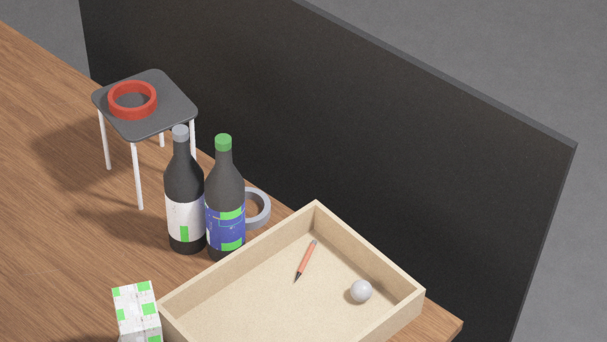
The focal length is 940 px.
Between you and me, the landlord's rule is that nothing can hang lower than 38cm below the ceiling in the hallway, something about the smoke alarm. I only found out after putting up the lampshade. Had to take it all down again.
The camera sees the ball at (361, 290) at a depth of 176cm.
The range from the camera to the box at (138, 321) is 153cm.
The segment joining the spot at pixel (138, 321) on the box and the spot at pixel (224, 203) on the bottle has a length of 30cm.
